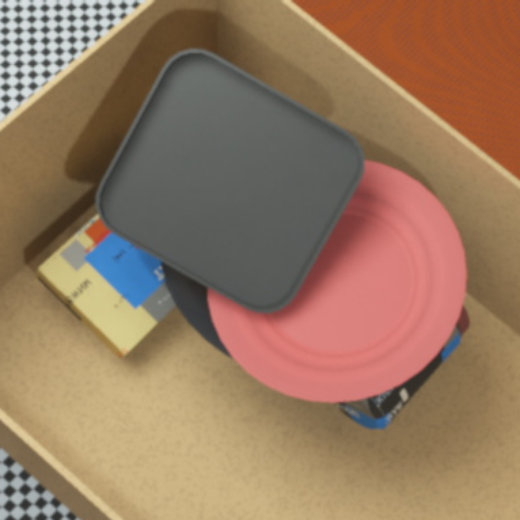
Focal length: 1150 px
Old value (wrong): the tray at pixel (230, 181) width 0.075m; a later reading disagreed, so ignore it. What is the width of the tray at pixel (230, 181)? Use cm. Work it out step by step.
Distance ≈ 92.5 cm
Edge pixels: (132, 126), (327, 236)
Size in pixels = √((327 - 132)² + (236 - 126)²) = 224 px
True size = distance · size in pixels / focal length = 92.5 · 224 / 1150 = 18.0 cm
